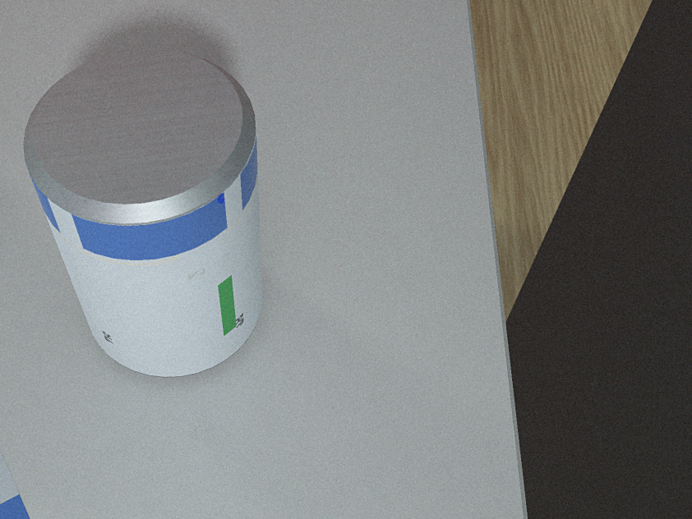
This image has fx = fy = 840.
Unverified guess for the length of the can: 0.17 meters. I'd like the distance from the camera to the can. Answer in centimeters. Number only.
24.5
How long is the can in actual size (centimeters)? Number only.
12.4
